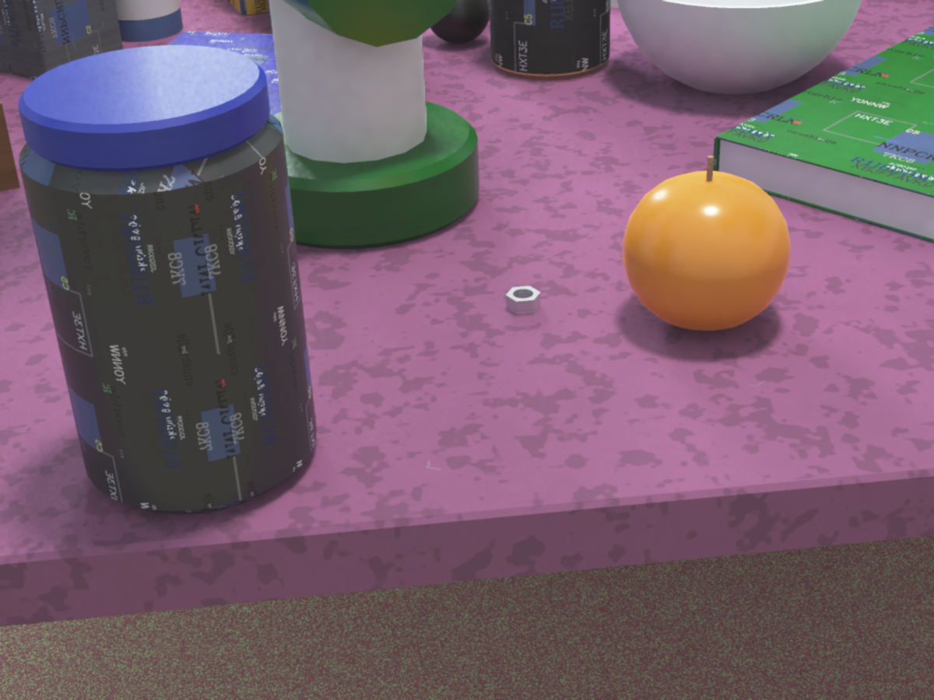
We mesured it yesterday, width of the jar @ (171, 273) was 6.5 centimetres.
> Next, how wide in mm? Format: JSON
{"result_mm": 65}
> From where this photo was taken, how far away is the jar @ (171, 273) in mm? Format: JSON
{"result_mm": 344}
